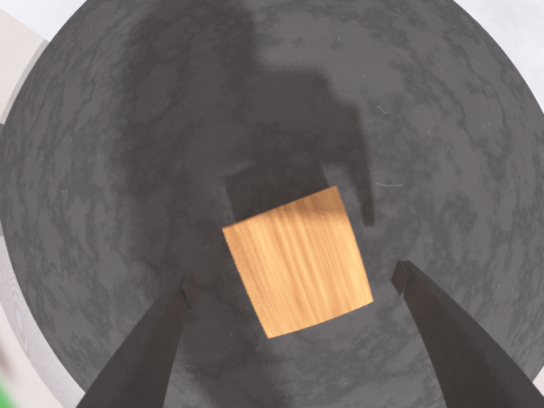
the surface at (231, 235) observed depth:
4.2 in
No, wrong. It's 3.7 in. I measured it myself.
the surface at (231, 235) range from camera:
3.7 in
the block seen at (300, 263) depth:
3.6 in
